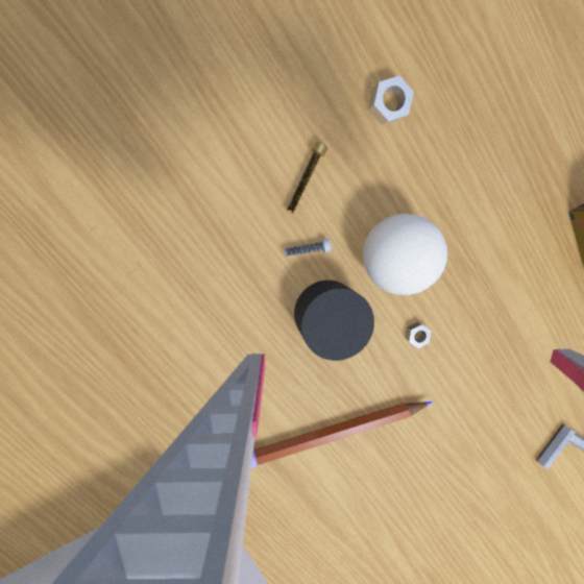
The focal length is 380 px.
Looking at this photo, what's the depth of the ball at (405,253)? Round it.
18 cm
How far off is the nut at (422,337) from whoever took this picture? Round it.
23 cm
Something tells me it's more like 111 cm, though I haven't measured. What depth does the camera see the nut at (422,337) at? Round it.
23 cm
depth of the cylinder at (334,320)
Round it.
20 cm
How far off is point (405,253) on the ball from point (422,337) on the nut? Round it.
8 cm
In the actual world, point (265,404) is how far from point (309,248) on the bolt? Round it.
10 cm
